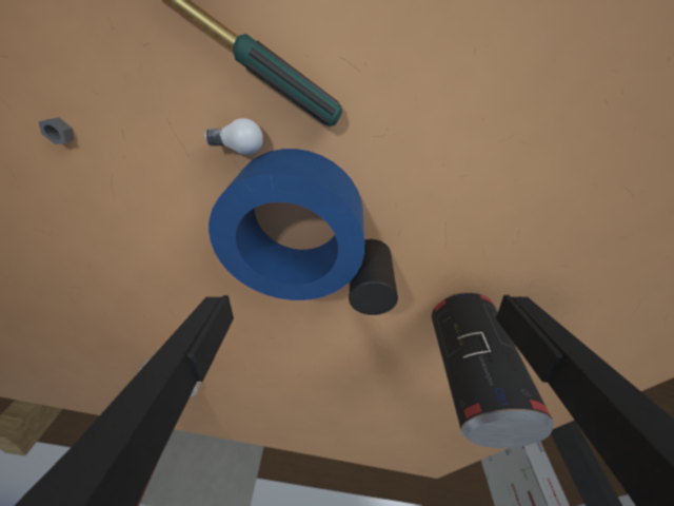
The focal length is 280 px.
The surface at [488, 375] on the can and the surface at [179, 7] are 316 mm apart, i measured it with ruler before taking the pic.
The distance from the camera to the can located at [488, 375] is 218 mm.
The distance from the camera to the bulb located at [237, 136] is 182 mm.
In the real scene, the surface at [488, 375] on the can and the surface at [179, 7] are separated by 316 mm, point to point.
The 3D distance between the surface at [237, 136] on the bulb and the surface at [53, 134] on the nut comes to 149 mm.
